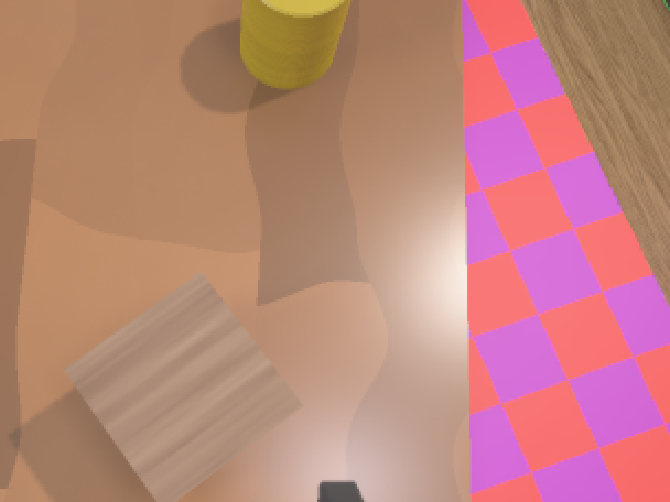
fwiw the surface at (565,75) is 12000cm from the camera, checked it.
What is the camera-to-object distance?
That 12000cm doesn't fit this picture. I'd estimate 140.3cm.
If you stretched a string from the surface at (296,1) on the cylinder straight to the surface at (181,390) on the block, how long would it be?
13.2cm.
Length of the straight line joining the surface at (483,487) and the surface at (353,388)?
5.6cm.
